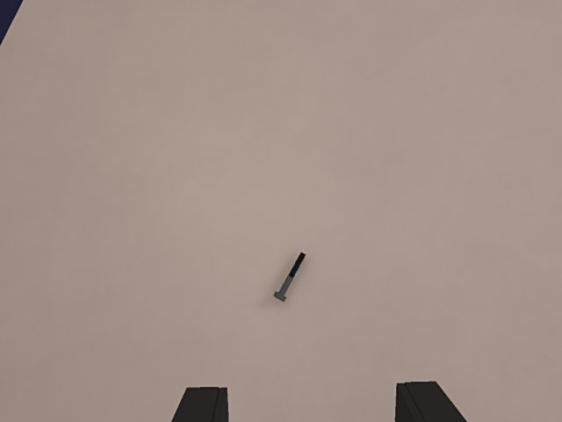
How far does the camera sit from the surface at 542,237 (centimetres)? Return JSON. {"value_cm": 22.5}
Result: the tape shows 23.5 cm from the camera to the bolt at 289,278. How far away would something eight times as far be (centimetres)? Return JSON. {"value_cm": 188}
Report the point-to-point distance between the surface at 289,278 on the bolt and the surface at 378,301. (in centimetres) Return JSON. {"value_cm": 5.3}
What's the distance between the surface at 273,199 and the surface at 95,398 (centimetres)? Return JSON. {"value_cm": 16.2}
